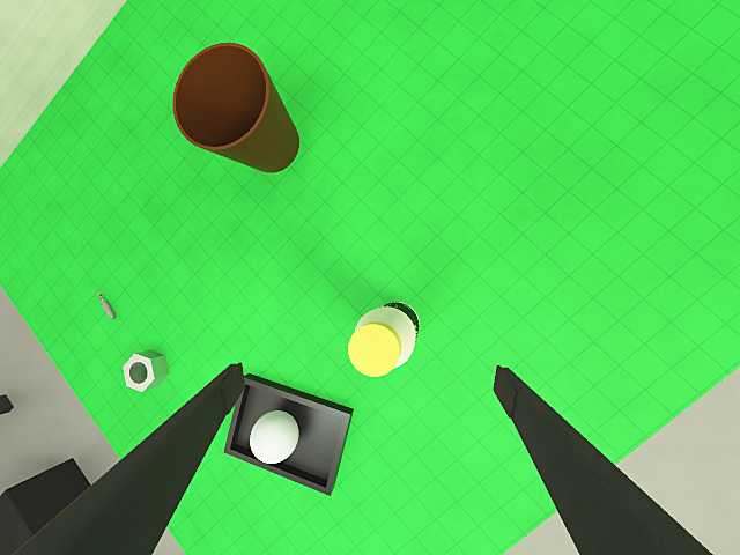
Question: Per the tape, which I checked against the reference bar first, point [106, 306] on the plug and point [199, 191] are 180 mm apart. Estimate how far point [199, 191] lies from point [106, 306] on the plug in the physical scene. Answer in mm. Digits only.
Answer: 180

